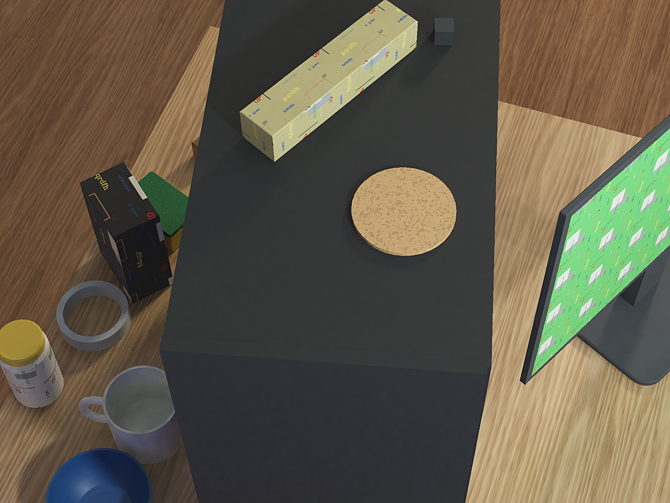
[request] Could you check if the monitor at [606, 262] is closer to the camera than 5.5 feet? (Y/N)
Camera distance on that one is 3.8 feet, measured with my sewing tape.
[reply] Y
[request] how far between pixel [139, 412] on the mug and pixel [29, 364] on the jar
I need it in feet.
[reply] 0.4 feet
